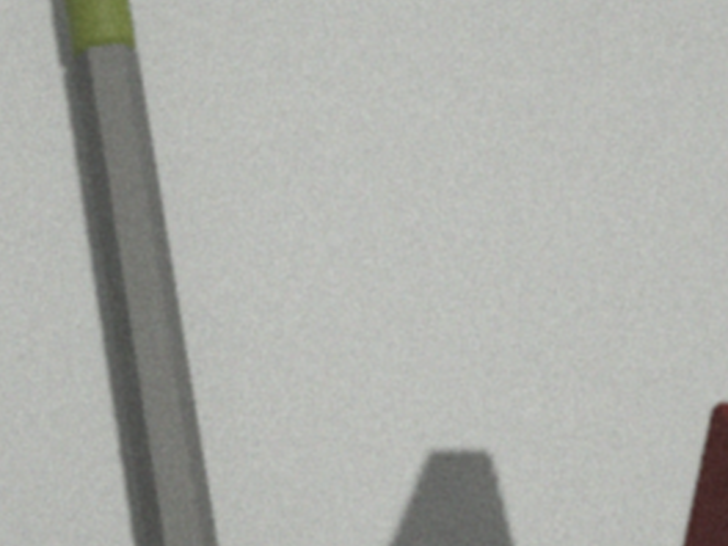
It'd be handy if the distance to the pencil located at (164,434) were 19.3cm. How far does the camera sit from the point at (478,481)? ~17.1cm
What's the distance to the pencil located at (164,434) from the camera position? ~15.4cm
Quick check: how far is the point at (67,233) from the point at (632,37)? ~9.4cm
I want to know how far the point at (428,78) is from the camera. ~18.1cm
